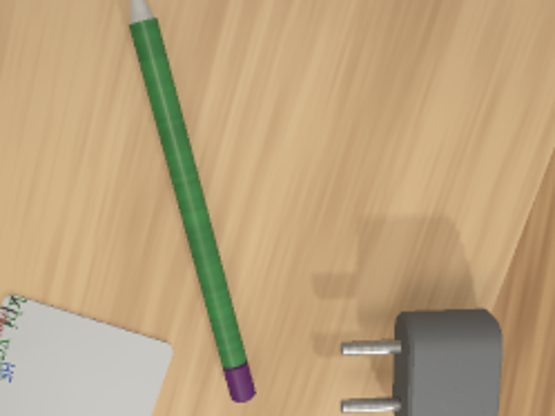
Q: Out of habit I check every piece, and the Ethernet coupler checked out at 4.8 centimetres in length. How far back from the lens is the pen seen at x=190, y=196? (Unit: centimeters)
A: About 21.2 centimetres.
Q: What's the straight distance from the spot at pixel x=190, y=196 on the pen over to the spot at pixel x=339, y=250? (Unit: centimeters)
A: About 4.9 centimetres.
